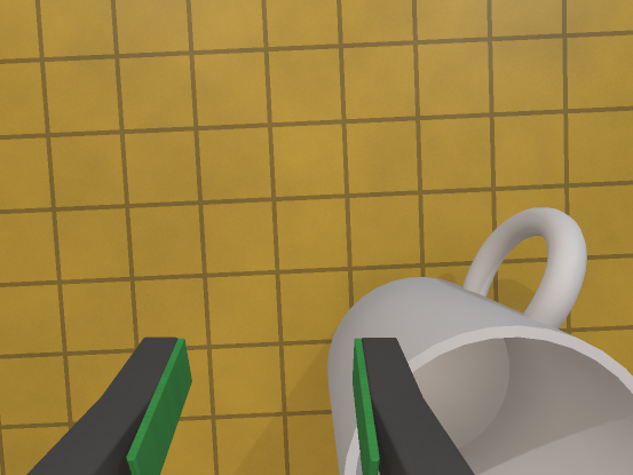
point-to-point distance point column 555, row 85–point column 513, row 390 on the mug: 0.14m.
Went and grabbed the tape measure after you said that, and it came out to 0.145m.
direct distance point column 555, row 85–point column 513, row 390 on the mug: 0.145m.
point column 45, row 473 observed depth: 0.067m.
